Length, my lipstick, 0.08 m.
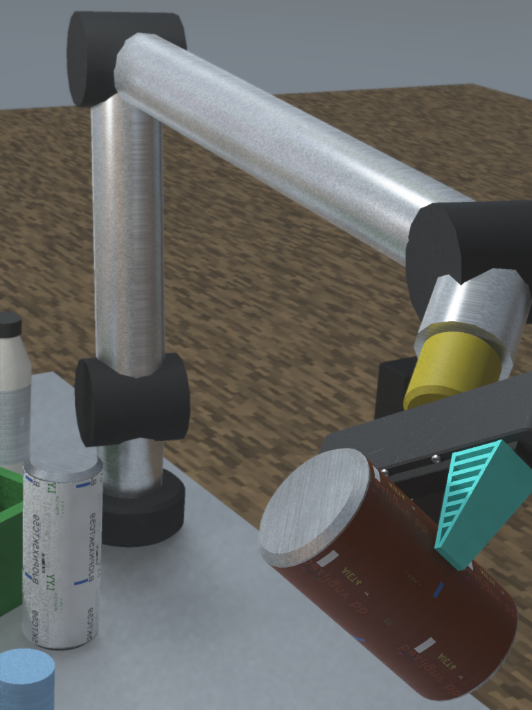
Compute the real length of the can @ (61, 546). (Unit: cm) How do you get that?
Distance from the camera ≈ 98.8 cm
Edge pixels: (62, 650), (63, 445)
Apparent size = √((63 - 62)² + (650 - 445)²) = 205 px
Focal length ≈ 1450 px
Actual size = distance from the camera · apparent size / focal length = 98.8 · 205 / 1450 = 14.0 cm
